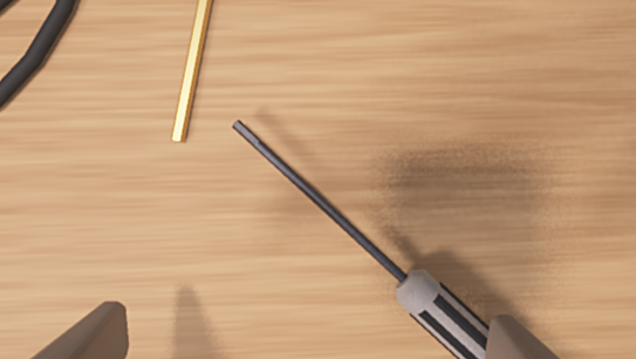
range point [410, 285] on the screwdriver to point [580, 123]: 8.6 cm
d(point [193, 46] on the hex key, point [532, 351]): 13.7 cm
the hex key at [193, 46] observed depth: 17.7 cm
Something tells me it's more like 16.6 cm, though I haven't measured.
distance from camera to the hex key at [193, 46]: 17.7 cm
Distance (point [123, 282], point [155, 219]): 2.4 cm
